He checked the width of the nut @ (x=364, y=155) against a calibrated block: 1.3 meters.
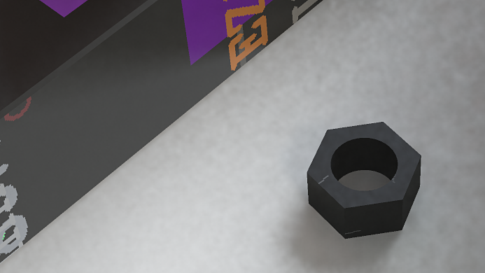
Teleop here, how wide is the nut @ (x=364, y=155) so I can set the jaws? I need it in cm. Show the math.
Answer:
1.3 meters can't be right, so I'll go by the picture.
Depth ~ 27.4 cm
Opposite edges: (308, 188), (420, 172)
Size in pixels = sqrt((420 - 308)**2 + (188 - 172)**2) = 113 px
Focal length ~ 1440 px
True size = depth * size in pixels / focal length = 27.4 * 113 / 1440 = 2.2 cm
